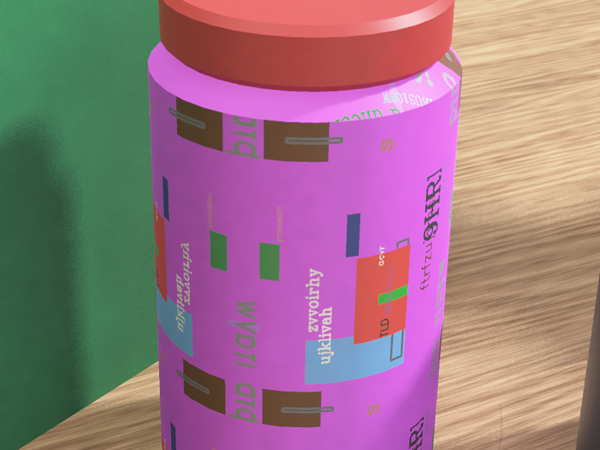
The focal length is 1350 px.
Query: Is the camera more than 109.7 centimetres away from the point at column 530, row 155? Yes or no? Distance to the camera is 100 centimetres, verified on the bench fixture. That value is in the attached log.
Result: No
